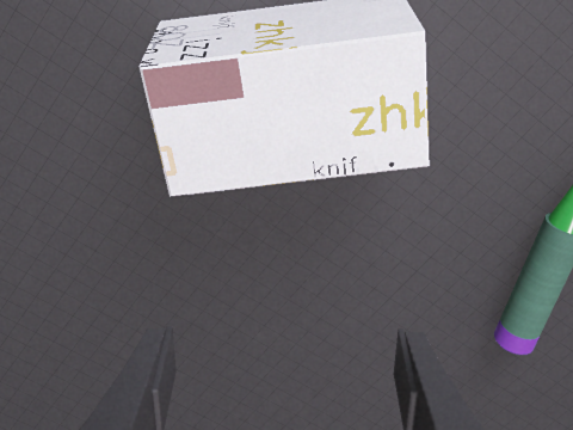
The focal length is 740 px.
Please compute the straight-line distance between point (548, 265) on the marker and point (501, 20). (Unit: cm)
9.4
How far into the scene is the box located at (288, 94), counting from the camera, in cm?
21.1
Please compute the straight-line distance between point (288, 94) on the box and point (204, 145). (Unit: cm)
2.9
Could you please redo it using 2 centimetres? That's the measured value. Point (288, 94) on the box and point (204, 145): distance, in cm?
2
